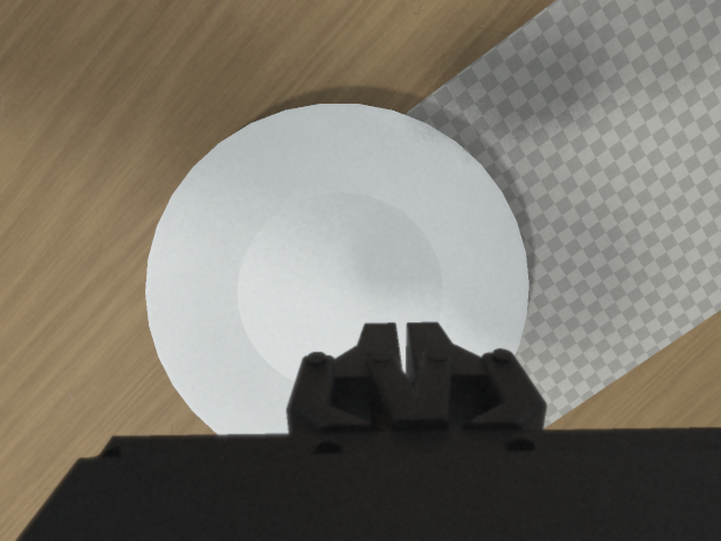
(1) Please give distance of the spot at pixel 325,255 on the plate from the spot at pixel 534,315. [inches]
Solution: 5.5
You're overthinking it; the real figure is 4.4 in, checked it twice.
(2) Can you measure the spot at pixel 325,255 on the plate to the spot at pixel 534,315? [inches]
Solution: 4.4
